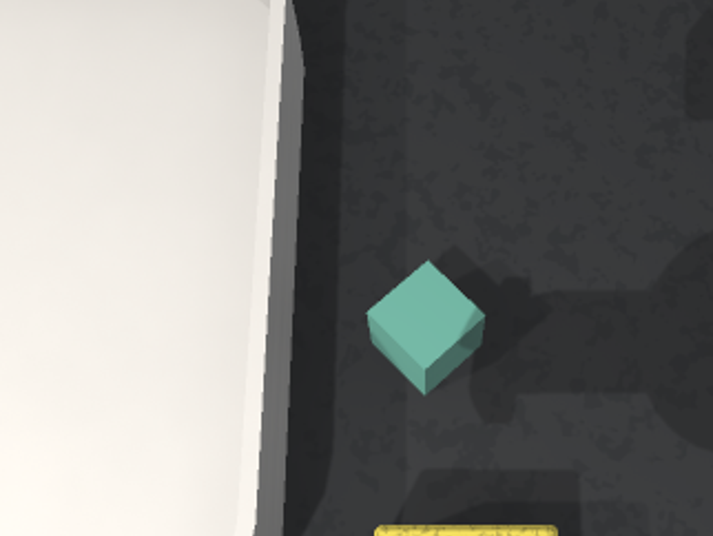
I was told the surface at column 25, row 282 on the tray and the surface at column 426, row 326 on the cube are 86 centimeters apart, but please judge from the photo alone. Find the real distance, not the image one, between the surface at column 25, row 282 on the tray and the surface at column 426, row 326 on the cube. 15.2 centimeters.
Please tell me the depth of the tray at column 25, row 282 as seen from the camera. 34 centimeters.
